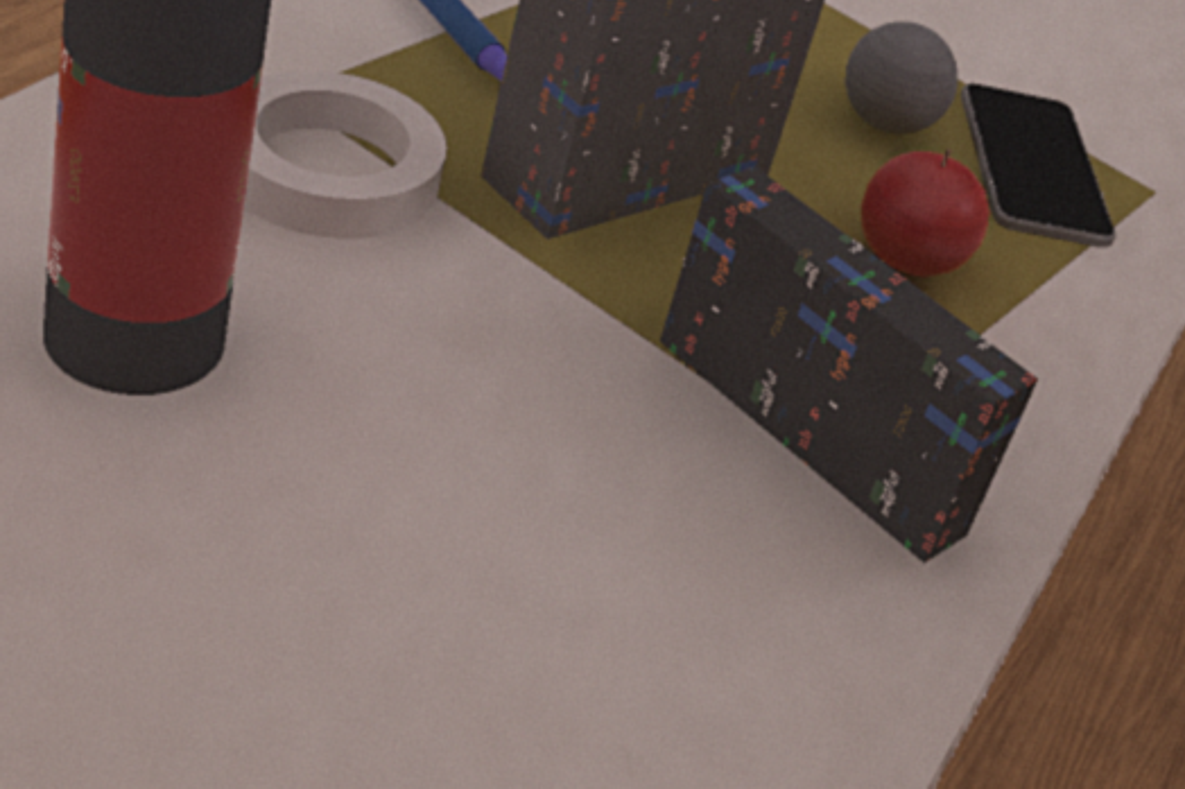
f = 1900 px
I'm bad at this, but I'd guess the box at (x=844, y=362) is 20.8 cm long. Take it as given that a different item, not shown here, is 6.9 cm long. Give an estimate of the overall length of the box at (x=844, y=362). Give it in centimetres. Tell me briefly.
The longest visible dimension of the box at (x=844, y=362) is 17.5 cm.

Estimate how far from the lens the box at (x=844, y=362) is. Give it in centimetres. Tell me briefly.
The box at (x=844, y=362) sits 83.2 cm from the camera.

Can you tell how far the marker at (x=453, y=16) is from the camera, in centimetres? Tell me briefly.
The z-distance from the camera to the marker at (x=453, y=16) is 108.2 cm.

